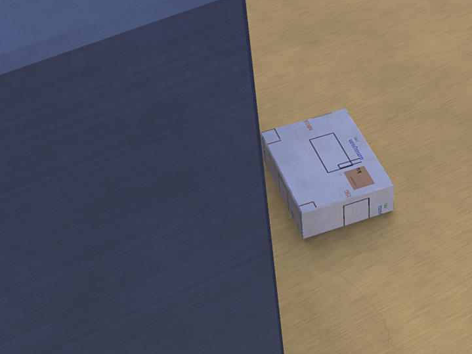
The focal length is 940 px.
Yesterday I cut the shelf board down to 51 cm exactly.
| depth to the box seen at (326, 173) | 53.4 cm |
